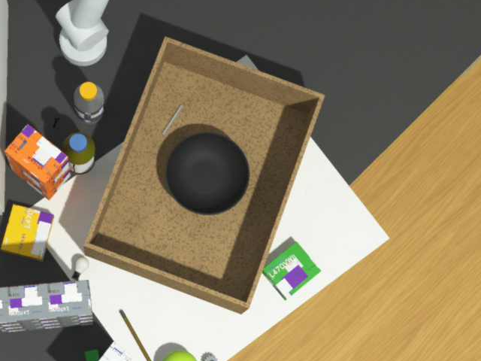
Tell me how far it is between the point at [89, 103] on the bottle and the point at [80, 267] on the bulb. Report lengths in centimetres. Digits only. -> 29
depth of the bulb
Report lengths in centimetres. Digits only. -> 204
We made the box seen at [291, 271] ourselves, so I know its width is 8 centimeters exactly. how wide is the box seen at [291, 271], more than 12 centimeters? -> no
